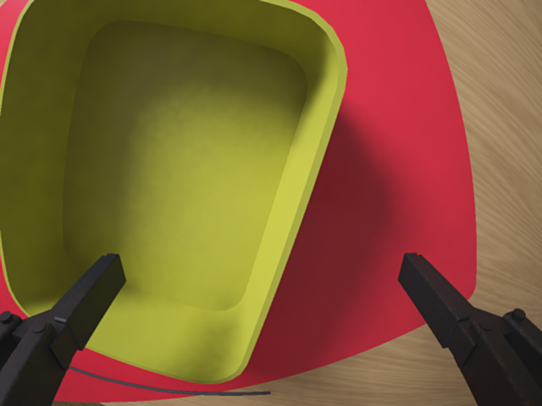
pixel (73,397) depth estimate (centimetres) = 19.1
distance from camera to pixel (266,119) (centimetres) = 12.3
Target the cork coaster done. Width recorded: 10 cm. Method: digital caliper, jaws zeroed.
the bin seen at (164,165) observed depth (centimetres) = 12.7
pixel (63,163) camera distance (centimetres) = 12.1
